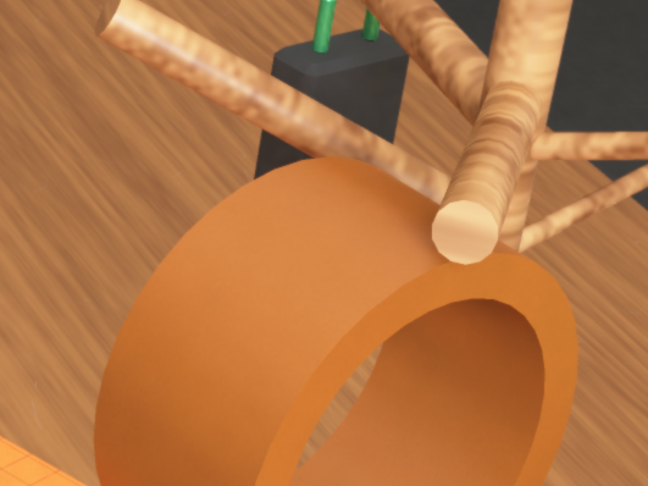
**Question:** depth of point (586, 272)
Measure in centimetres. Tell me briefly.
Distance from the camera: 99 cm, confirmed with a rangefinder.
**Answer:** The range from the camera to point (586, 272) is 99 cm.

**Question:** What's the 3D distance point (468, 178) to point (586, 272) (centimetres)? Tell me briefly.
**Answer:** The 3D distance between point (468, 178) and point (586, 272) comes to 51 cm.

